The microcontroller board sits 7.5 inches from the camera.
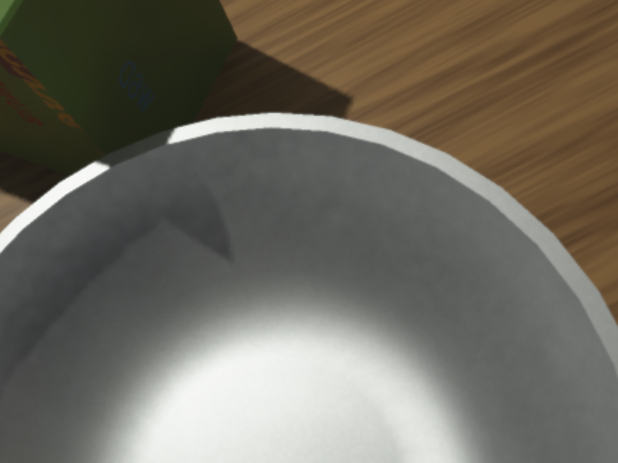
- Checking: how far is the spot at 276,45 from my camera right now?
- Close to 7.6 inches.
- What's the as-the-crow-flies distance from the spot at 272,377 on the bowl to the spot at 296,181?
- approx 1.5 inches
